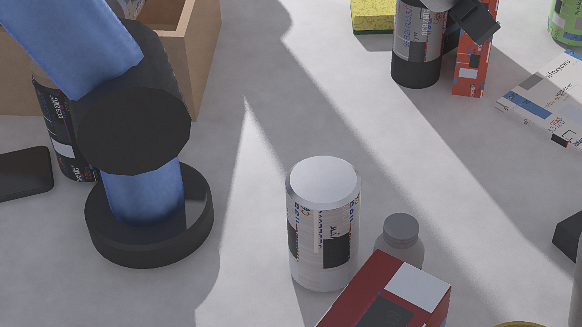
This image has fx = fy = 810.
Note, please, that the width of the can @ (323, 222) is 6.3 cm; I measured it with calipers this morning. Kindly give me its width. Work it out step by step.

Real span = 6.3 cm (your figure)
There's nothing to calculate: the width is 6.3 cm.
